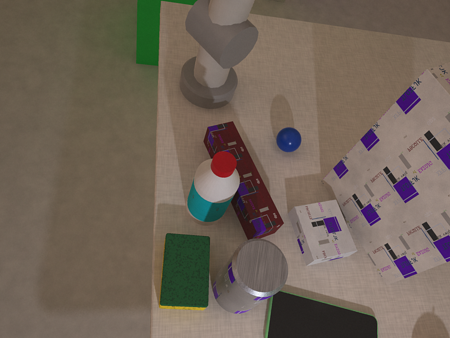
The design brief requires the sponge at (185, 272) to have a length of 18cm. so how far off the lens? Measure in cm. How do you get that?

Real span ≈ 9.6 cm
Edges: (183, 309), (189, 235)
Span in pixels = √((189 - 183)² + (309 - 235)²) = 74 px
Focal length ≈ 380 px
Depth = focal length × real span / span in pixels = 380 × 9.6 / 74 = 49.3 cm
